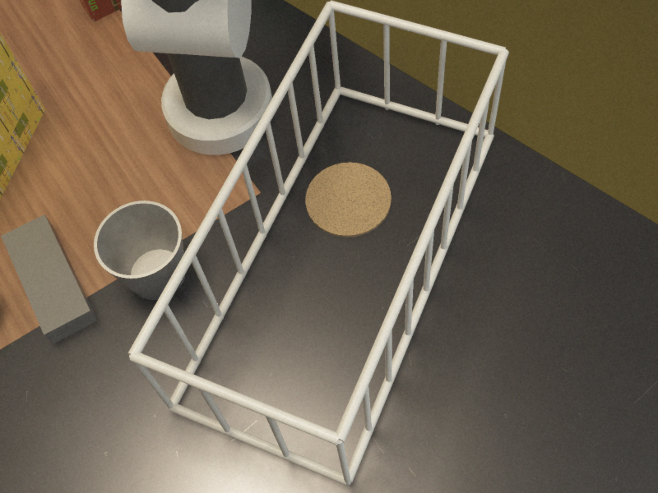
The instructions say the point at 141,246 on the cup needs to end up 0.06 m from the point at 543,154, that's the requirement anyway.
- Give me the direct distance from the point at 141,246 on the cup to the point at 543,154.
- about 1.13 m
